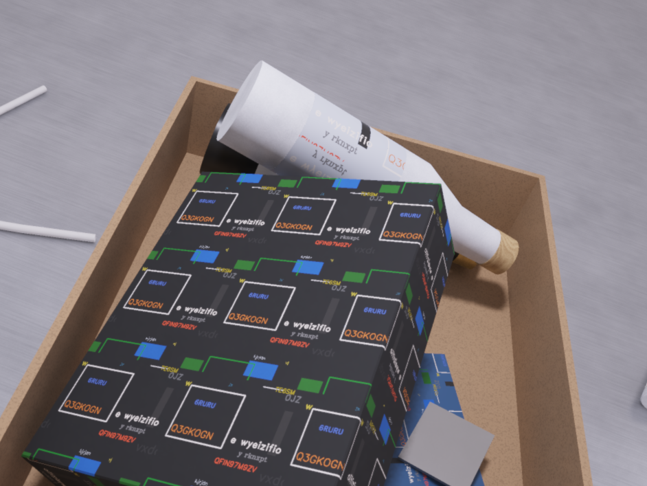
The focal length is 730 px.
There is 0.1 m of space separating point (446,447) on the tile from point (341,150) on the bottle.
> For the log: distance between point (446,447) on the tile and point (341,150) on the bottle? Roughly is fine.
From what you told me, 0.1 m.
